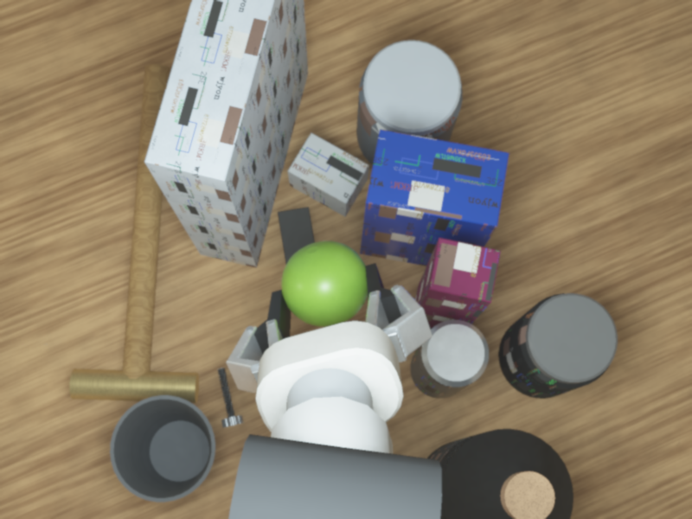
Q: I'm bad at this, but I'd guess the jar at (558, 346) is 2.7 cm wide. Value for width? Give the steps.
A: Distance ≈ 82.8 cm
Endpoints: (541, 300), (573, 390)
Apparent span = √((573 - 541)² + (390 - 300)²) = 96 px
Focal length ≈ 1050 px
Actual span = distance · apparent span / focal length = 82.8 · 96 / 1050 = 7.6 cm
